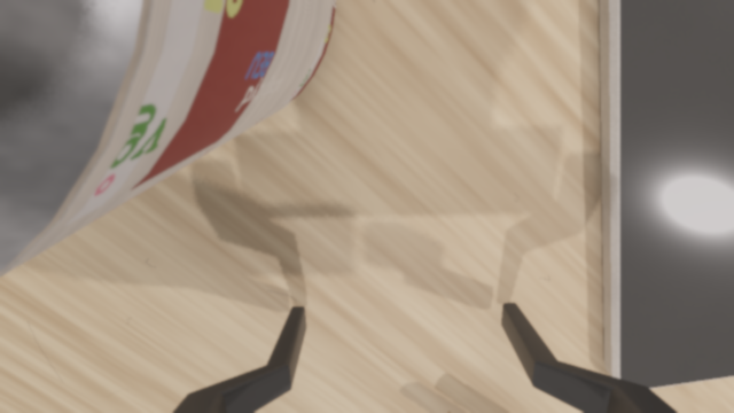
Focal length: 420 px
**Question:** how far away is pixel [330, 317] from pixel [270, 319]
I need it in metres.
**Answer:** 0.023 metres

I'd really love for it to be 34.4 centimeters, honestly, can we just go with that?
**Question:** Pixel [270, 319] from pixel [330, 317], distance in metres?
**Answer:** 0.023 metres

